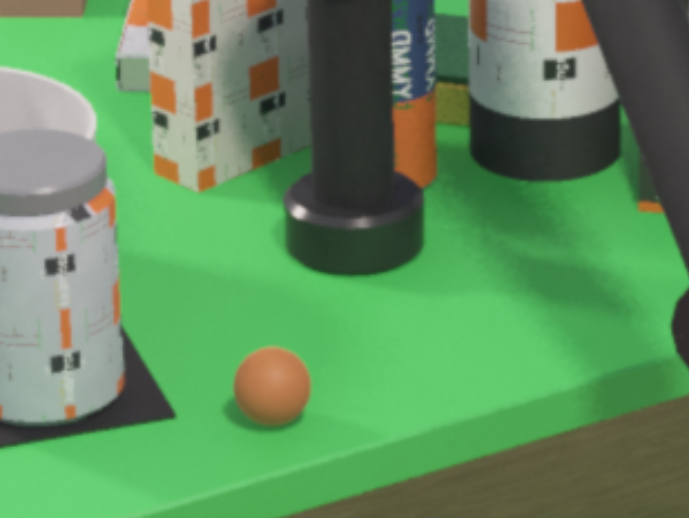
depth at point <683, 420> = 355cm
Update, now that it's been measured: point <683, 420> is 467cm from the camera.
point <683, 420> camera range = 467cm
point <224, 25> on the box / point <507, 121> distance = 22cm
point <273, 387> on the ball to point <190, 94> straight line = 39cm
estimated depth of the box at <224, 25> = 310cm
